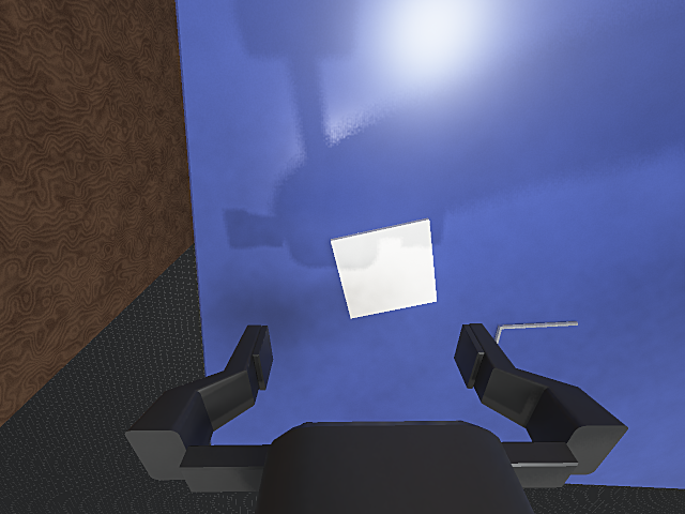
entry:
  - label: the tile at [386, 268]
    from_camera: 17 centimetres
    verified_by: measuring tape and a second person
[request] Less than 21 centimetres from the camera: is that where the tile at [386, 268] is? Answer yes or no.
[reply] Yes
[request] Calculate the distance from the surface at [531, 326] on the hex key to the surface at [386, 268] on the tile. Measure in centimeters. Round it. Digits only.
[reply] 11
